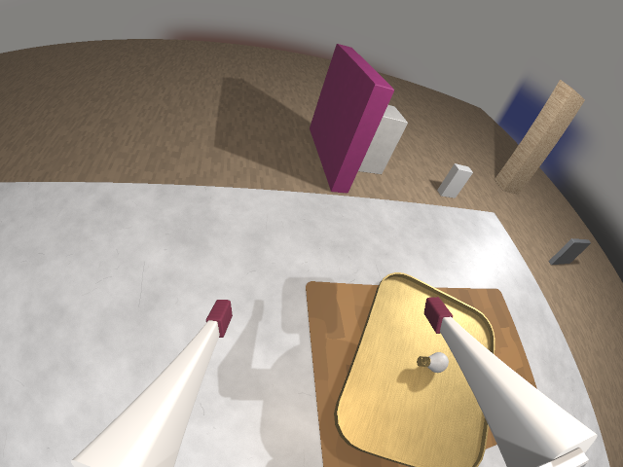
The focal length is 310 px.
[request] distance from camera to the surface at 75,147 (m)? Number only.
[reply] 1.622
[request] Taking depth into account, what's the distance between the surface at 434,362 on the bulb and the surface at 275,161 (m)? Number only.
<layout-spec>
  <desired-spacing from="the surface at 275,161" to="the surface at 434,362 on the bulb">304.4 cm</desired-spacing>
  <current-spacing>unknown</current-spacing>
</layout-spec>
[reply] 1.844
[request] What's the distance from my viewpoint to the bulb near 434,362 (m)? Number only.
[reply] 0.359
